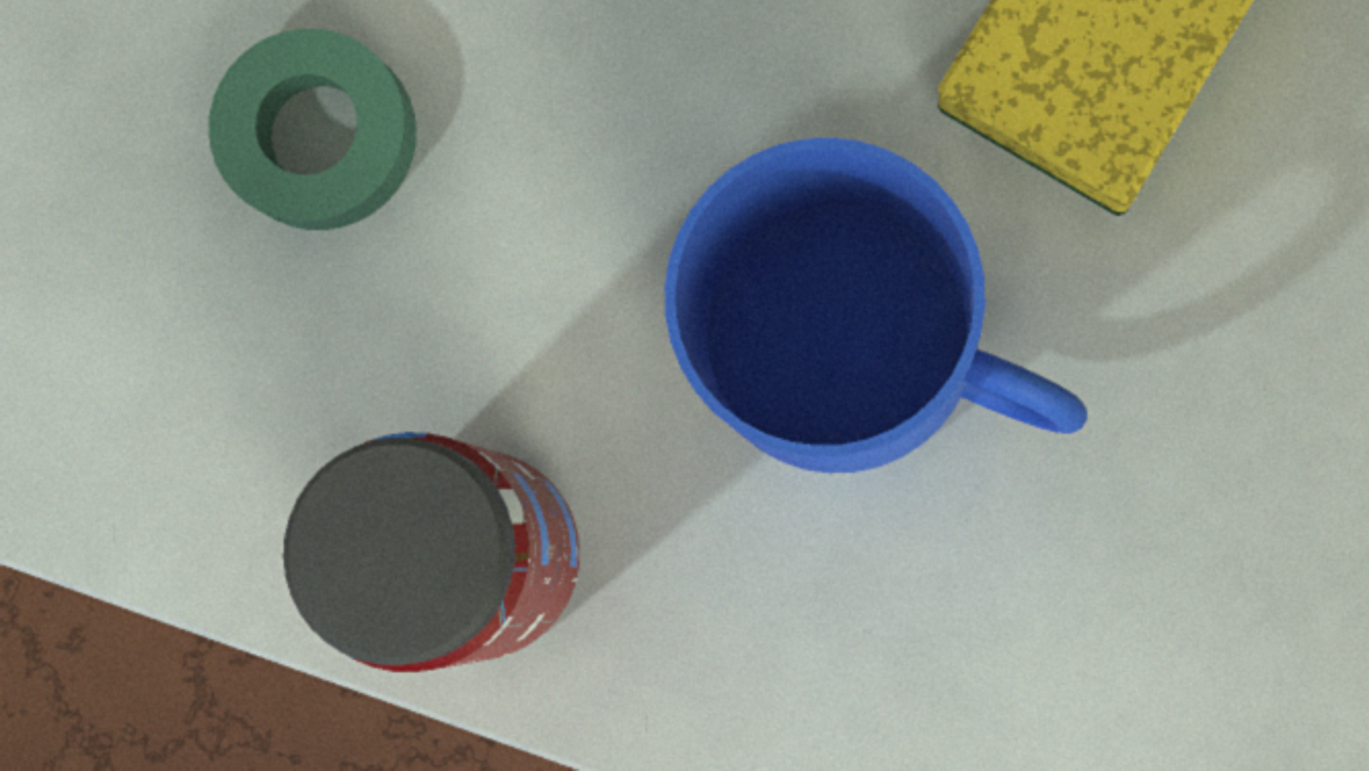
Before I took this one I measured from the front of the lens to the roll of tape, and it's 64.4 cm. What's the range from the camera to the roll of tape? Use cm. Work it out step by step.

Depth = 64.4 cm (as stated)
So the depth is 64.4 cm.
